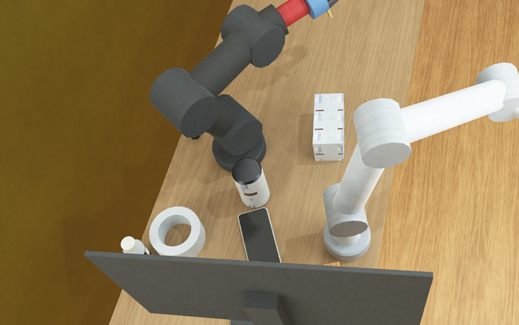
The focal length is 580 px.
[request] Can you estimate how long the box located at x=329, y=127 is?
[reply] About 15 centimeters.
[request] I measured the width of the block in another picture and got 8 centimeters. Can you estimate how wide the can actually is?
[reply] Roughly 6 centimeters.
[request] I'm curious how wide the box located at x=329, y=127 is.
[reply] About 7 centimeters.
